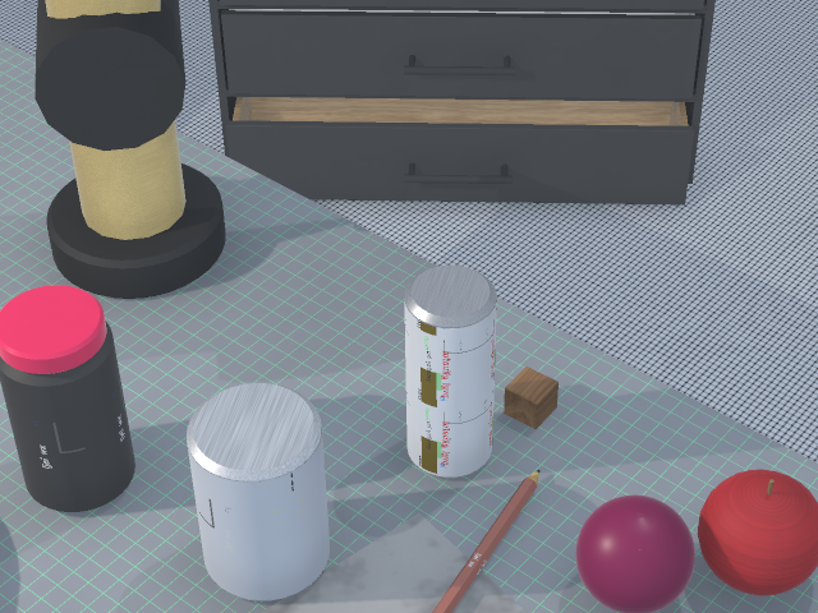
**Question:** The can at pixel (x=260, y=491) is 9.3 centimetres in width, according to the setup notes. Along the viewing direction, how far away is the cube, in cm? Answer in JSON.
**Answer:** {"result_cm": 137.6}

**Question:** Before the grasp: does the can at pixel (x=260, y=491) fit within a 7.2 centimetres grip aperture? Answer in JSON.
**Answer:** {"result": false}

